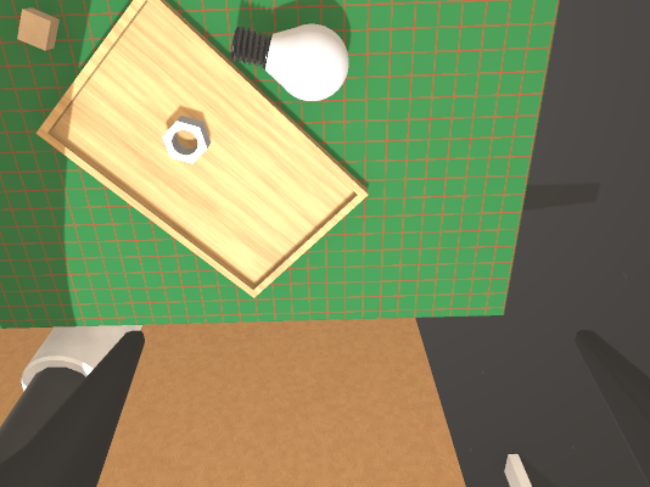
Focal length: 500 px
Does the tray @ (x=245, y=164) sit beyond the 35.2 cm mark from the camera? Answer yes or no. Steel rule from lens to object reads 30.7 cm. no
